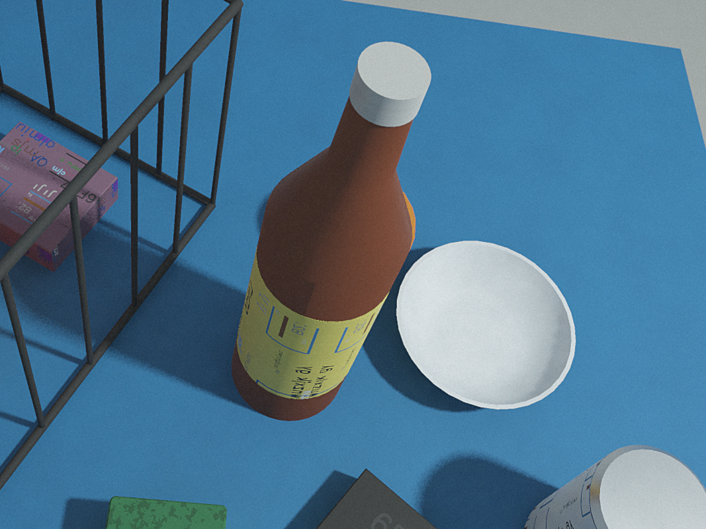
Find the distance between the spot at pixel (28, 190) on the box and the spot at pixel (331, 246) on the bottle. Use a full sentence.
A string stretched from the spot at pixel (28, 190) on the box to the spot at pixel (331, 246) on the bottle would measure 0.283 m.

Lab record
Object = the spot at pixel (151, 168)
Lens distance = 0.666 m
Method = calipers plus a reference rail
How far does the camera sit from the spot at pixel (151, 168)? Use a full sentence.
Seen from the camera, the spot at pixel (151, 168) lies at a depth of 0.666 m.

